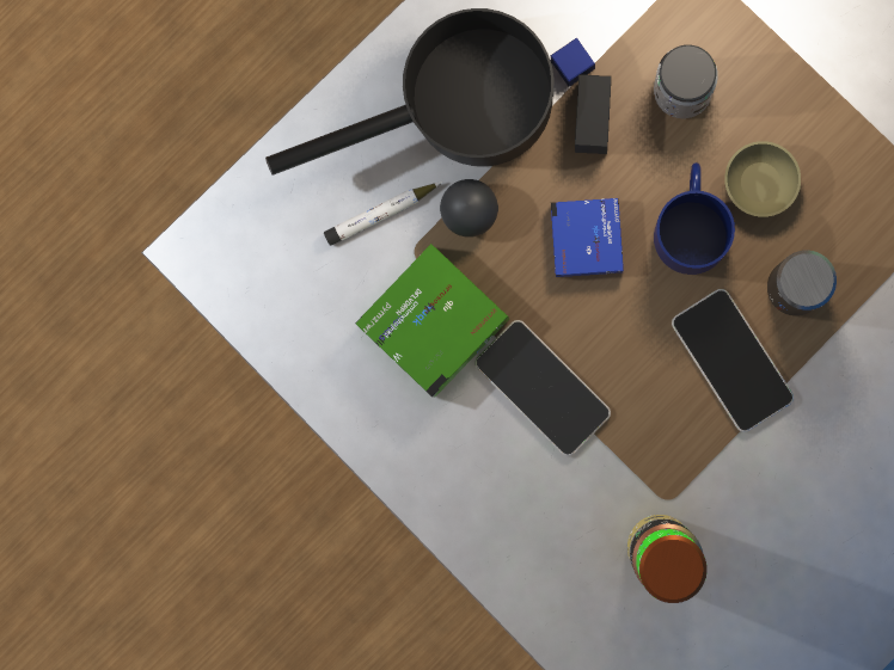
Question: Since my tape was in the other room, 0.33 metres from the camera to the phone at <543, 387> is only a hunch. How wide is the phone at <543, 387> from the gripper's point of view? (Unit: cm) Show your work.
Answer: Depth ≈ 227.5 cm
Edge pixels: (520, 411), (565, 365)
Size in the image = √((565 − 520)² + (411 − 365)²) = 64 px
Focal length ≈ 1980 px
True size = depth × size in the image ÷ focal length = 227.5 × 64 ÷ 1980 = 7.4 cm
